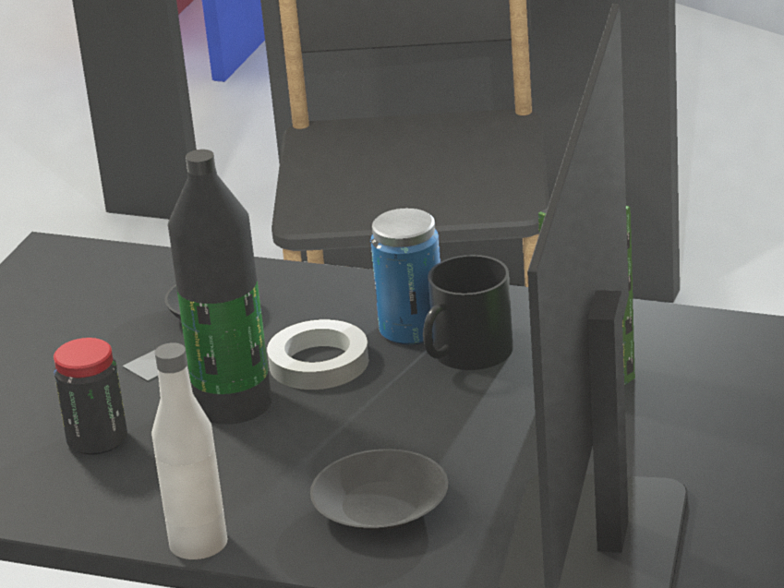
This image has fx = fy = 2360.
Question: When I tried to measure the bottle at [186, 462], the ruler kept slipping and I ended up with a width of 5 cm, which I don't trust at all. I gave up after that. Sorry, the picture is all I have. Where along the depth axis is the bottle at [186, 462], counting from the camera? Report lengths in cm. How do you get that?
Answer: Physical size ≈ 5.8 cm
Endpoints: (155, 455), (213, 446)
Apparent size = √((213 - 155)² + (455 - 446)²) = 59 px
Distance from the camera = focal length · physical size / apparent size = 2360 · 5.8 / 59 = 232.0 cm
